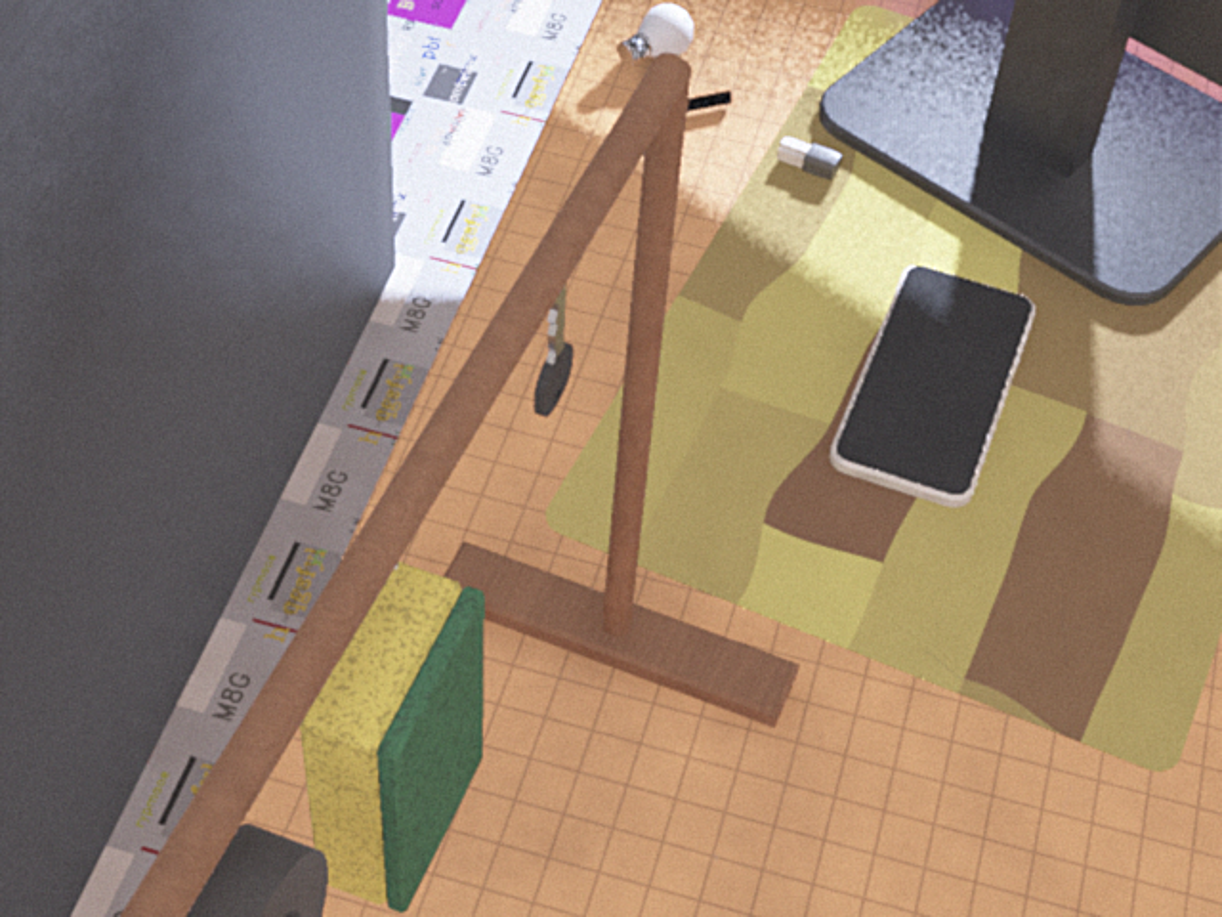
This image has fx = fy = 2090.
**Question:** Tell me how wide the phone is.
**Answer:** 68 mm

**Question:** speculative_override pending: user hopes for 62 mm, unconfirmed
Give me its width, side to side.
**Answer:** 68 mm

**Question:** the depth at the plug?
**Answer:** 1108 mm

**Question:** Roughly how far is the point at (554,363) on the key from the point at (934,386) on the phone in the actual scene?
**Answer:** 410 mm

